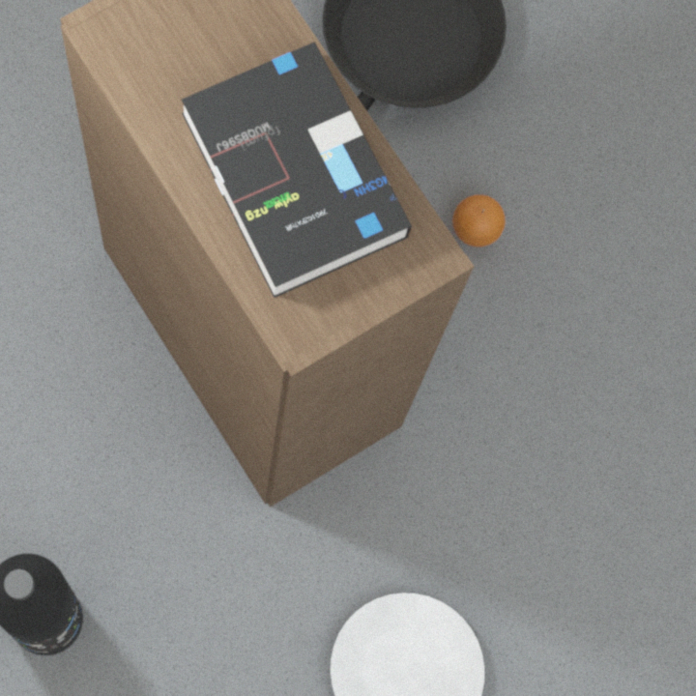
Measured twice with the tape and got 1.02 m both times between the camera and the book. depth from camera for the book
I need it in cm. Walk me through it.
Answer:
Distance from the camera ≈ 102.0 cm (your figure)
No estimate is needed, so the answer is 102.0 cm.
